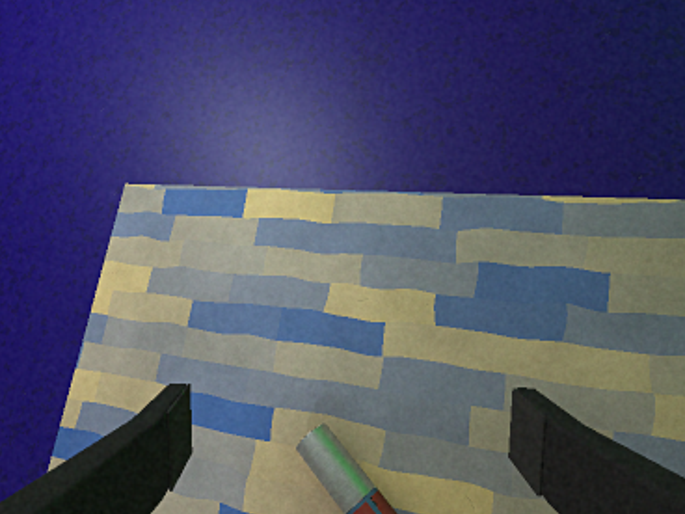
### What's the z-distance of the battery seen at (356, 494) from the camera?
approximately 238 mm

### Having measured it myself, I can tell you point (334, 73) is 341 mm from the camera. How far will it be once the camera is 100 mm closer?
241 mm

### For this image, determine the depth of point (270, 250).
approximately 312 mm

